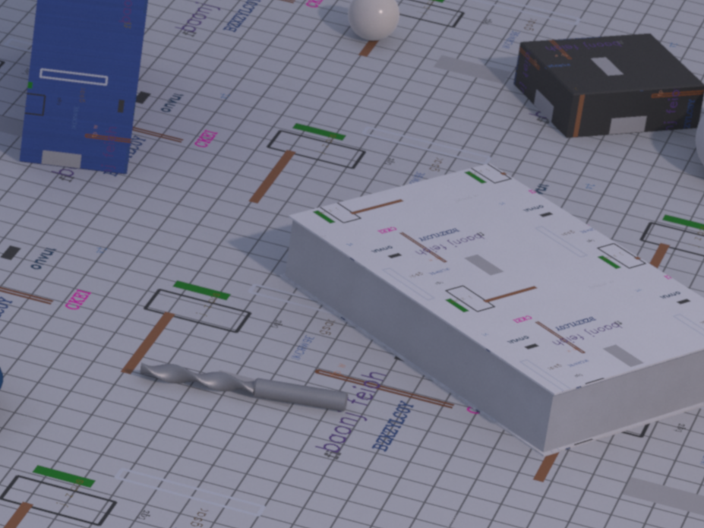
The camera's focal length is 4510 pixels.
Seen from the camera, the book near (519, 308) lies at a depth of 7.4 ft.
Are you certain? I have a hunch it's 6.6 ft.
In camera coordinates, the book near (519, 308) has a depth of 7.4 ft.
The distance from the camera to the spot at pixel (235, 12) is 8.6 ft.
